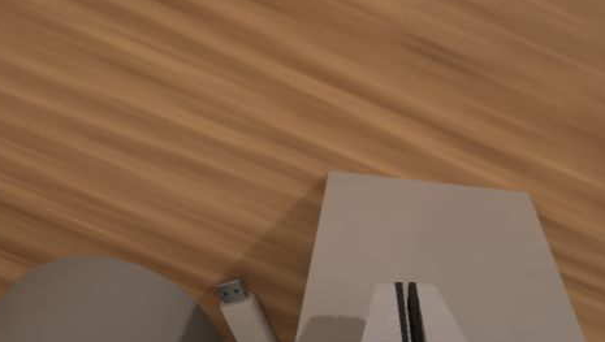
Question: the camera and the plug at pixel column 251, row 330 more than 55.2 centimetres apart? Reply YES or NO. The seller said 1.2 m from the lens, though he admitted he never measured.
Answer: NO

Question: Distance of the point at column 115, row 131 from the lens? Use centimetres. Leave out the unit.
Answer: 19.1

